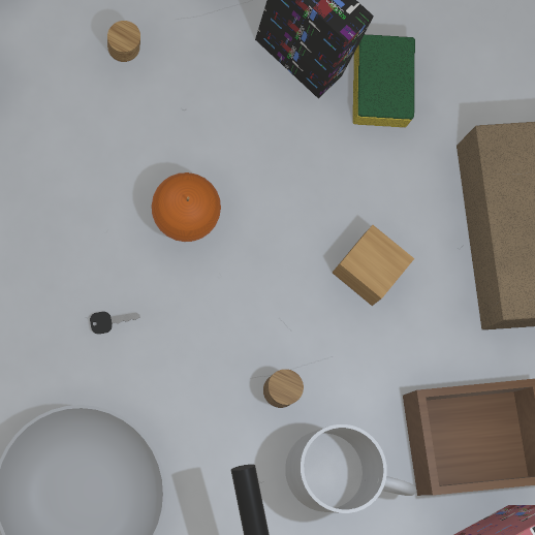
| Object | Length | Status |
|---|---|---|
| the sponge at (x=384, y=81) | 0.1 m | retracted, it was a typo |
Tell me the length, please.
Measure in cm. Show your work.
Depth ≈ 135.3 cm
Edge pixels: (382, 125), (385, 36)
Apparent size = √((385 − 382)² + (125 − 36)²) = 89 px
Focal length ≈ 1340 px
Physical size = depth × apparent size ÷ focal length = 135.3 × 89 ÷ 1340 = 9.0 cm
